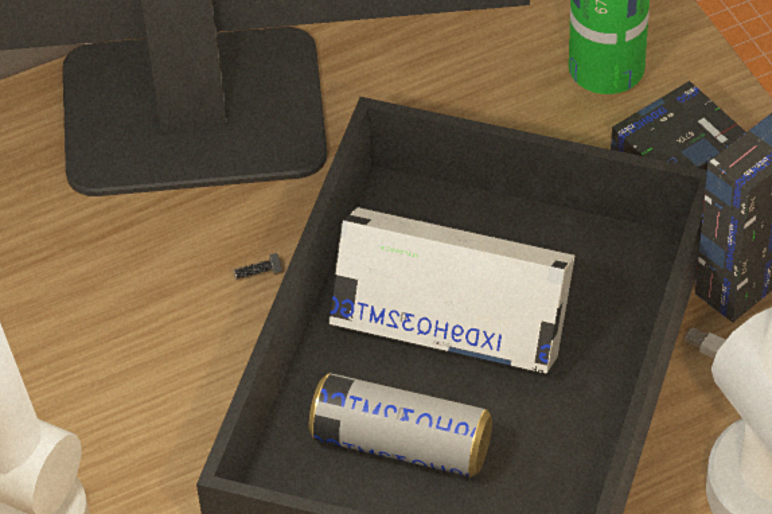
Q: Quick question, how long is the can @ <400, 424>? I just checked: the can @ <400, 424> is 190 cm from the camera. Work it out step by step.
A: Distance ≈ 190.0 cm (from the question)
Edge pixels: (313, 404), (487, 445)
Size in pixels = √((487 - 313)² + (445 - 404)²) = 179 px
Focal length ≈ 2630 px
True size = distance × size in pixels / focal length = 190.0 × 179 / 2630 = 12.9 cm
